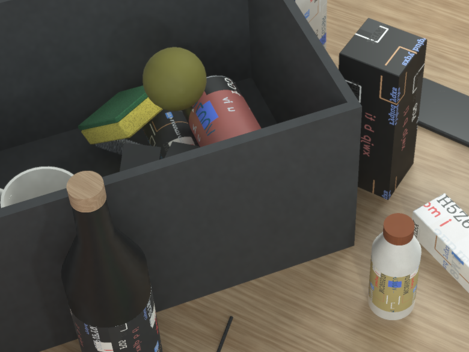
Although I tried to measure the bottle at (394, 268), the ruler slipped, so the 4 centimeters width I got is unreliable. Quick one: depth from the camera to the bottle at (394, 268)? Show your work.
Physical span: about 4.8 cm
Edge pixels: (370, 264), (418, 268)
Span in the image = sqrt((418 - 370)^2 + (268 - 264)^2) = 48 px
Focal length: about 1100 px
Depth = focal length * physical span / span in the image = 1100 * 4.8 / 48 = 110.0 cm
